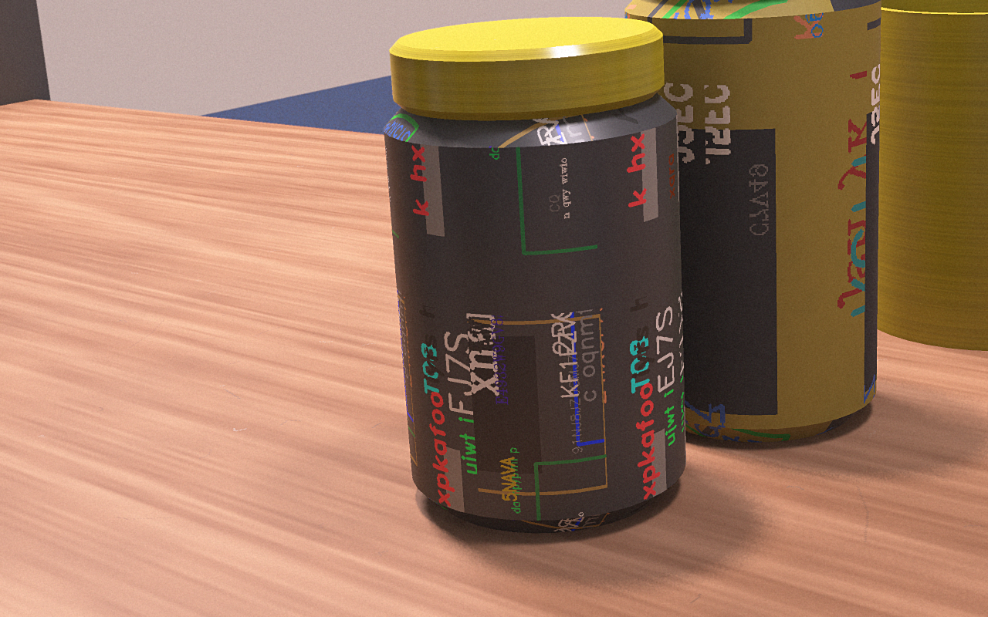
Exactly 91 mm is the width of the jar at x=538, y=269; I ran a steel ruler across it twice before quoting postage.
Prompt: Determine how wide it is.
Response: 91 mm

